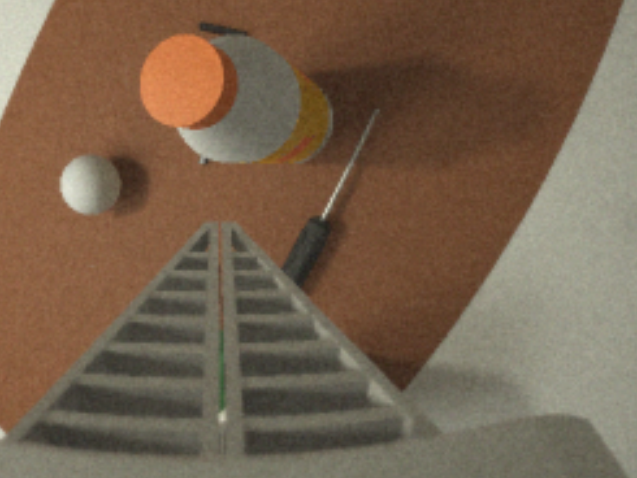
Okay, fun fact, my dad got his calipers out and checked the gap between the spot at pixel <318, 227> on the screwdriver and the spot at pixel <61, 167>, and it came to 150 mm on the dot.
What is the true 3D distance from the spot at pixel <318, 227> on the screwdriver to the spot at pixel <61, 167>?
Straight line: 150 mm.
